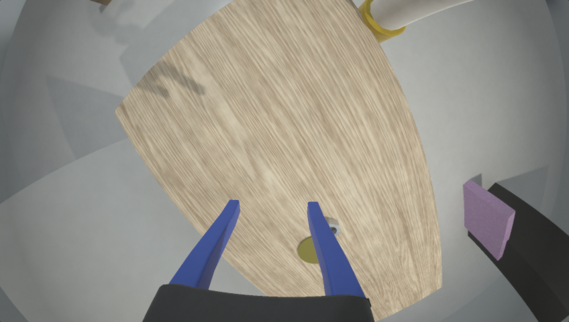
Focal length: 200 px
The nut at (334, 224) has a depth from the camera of 40.2 centimeters.
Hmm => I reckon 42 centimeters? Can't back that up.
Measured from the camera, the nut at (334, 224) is 40.2 centimeters away.
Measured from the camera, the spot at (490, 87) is 95.6 centimeters away.
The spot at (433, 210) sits 41.6 centimeters from the camera.
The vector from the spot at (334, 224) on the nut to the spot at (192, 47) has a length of 44.9 centimeters.
